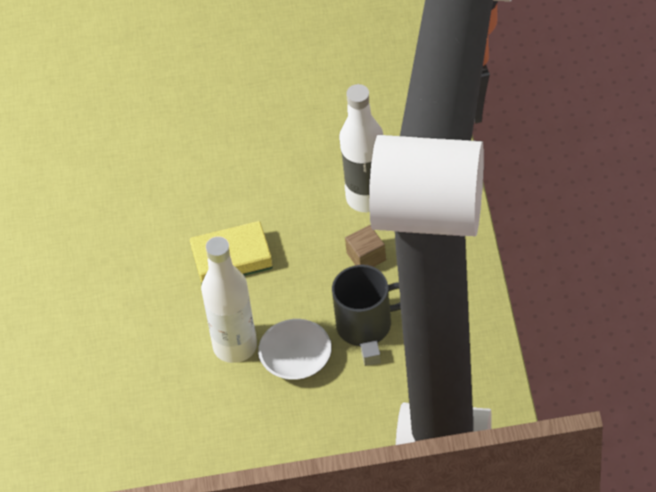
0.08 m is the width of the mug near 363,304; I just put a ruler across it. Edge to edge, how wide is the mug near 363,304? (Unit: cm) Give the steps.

Physical span = 8.0 cm (from the question)
Answer: 8.0 cm
